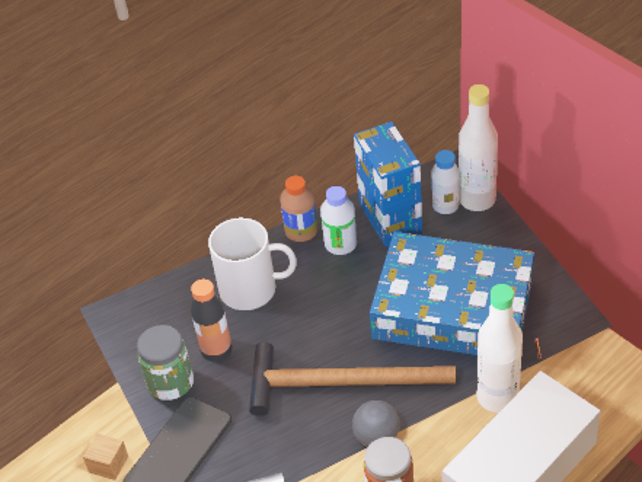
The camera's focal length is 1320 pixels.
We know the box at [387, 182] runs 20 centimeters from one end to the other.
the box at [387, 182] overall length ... 20 centimeters
